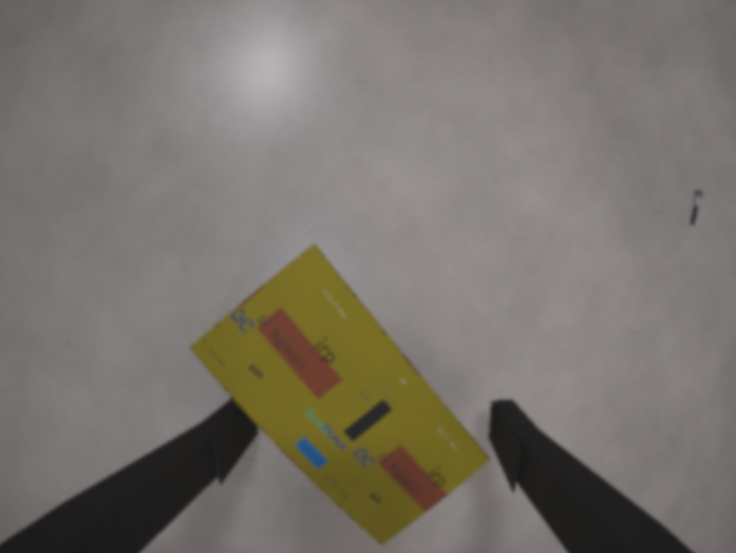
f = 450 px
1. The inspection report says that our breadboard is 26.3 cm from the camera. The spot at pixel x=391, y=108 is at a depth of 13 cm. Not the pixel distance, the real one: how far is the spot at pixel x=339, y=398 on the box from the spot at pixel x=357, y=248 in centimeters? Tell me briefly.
Straight line: 4.5 cm.
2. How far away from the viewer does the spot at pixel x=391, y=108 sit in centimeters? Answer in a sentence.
You said it's 13 cm.
